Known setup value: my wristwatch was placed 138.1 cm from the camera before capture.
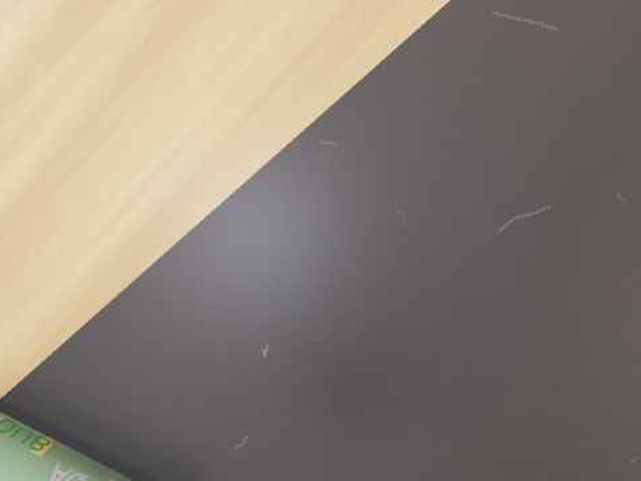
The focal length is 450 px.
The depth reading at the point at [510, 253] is 9.9 cm.
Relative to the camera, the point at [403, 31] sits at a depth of 9.4 cm.
